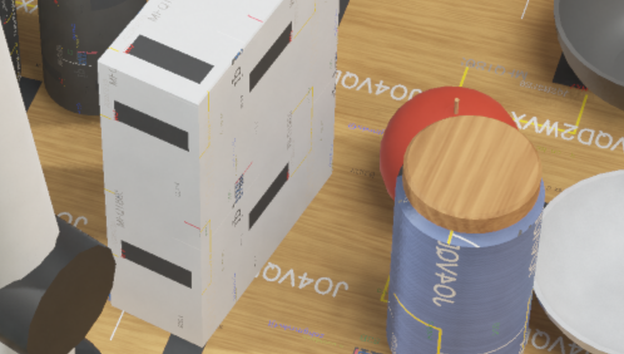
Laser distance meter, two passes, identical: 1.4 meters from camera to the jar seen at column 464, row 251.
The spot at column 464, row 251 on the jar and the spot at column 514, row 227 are 0.029 meters apart.
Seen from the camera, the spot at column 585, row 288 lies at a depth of 1.539 meters.
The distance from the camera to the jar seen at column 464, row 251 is 1.4 meters.
